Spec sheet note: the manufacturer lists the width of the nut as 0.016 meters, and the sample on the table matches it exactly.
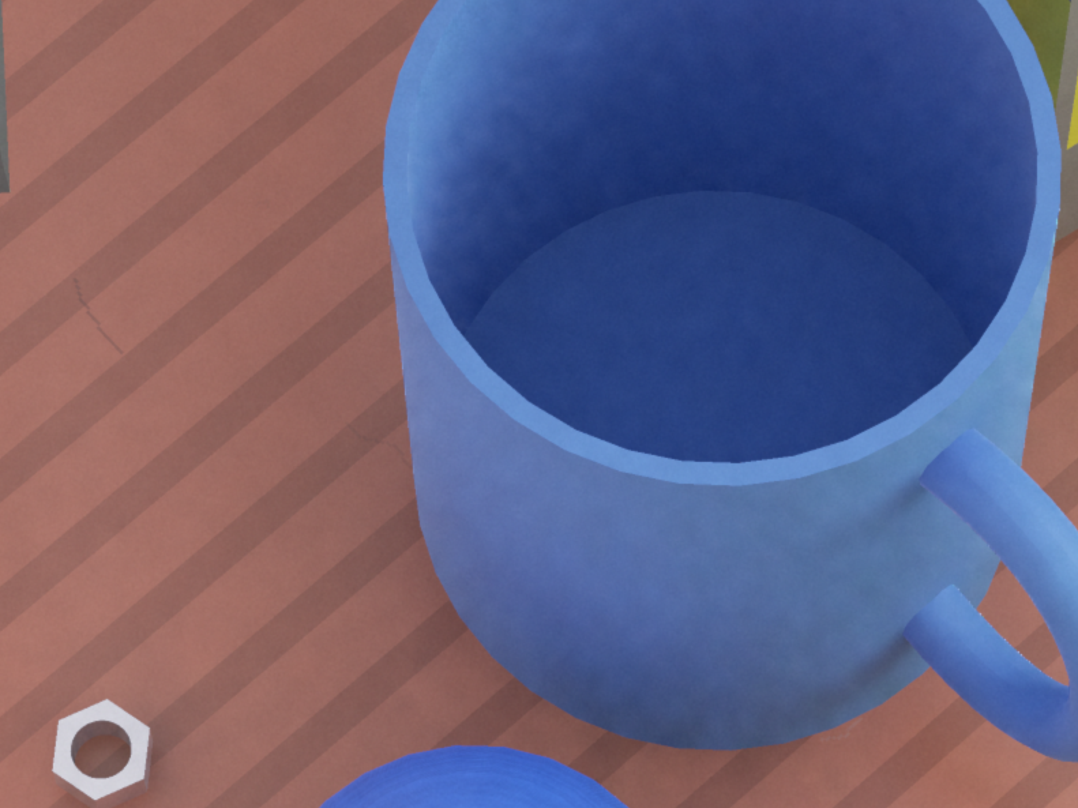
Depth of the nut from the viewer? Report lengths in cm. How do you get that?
Actual span = 1.6 cm (given)
Edges: (55, 777), (151, 735)
Apparent span = √((151 - 55)² + (777 - 735)²) = 105 px
Focal length ≈ 6680 px
Distance from the camera = focal length · actual span / apparent span = 6680 · 1.6 / 105 = 101.8 cm
